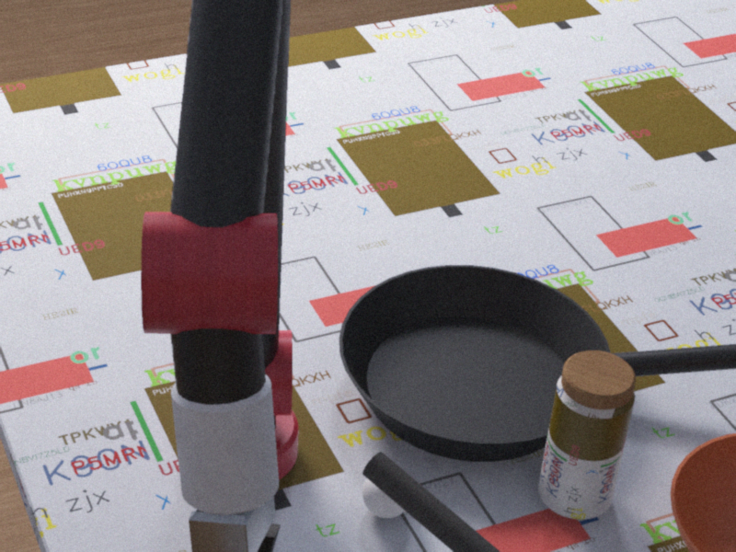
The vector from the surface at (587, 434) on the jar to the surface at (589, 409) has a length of 22mm.
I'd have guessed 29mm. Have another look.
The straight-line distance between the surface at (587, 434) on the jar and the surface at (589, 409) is 22mm.
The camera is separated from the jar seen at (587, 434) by 1148mm.
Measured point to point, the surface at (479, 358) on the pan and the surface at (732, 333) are 252mm apart.
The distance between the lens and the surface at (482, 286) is 1401mm.
